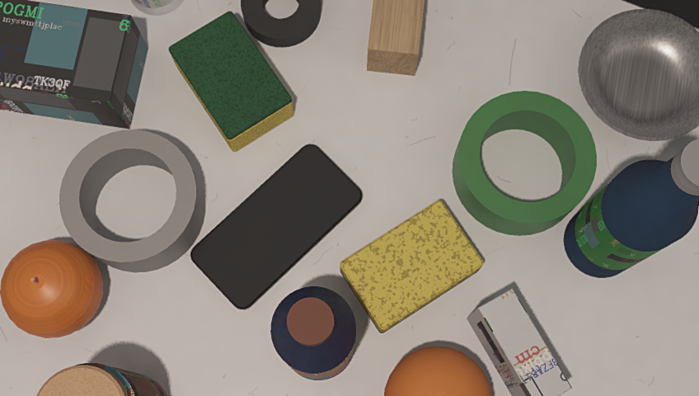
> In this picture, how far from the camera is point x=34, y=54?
Approx. 716 millimeters.
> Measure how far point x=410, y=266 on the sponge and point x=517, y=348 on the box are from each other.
Approx. 106 millimeters.
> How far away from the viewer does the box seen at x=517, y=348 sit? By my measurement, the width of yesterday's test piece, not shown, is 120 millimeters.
Approx. 656 millimeters.
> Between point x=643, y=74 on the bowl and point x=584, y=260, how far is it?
Approx. 182 millimeters.
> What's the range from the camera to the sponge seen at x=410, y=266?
Approx. 708 millimeters.
